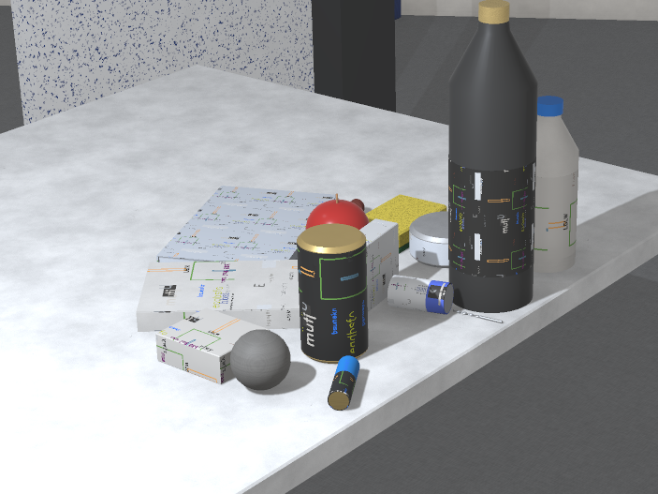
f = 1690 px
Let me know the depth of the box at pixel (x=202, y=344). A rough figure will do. 161 cm
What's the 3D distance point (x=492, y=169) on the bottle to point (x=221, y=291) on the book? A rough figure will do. 31 cm
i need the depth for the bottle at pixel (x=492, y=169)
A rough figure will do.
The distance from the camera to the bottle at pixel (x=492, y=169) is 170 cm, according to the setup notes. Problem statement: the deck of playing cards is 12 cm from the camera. 170 cm
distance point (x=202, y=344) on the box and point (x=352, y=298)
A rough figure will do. 15 cm
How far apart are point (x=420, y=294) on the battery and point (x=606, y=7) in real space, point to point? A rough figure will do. 350 cm
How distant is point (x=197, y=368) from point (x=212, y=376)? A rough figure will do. 2 cm
